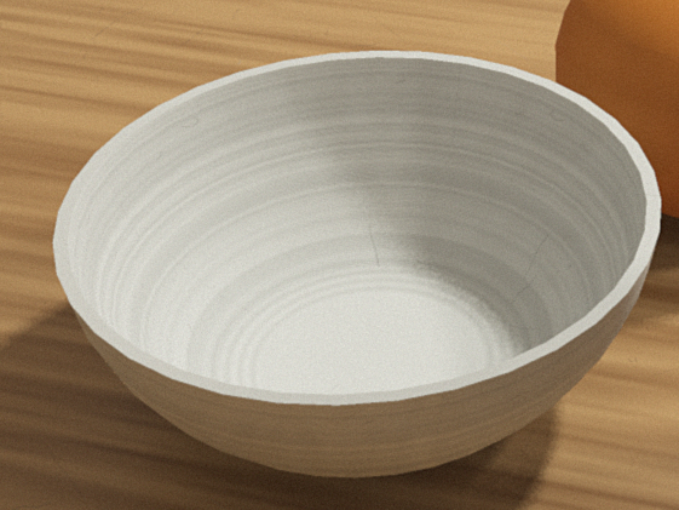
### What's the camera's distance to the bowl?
Roughly 50 centimetres.

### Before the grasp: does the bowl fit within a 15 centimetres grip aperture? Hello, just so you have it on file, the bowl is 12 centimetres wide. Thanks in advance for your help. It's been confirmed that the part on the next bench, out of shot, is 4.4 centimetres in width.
Yep.

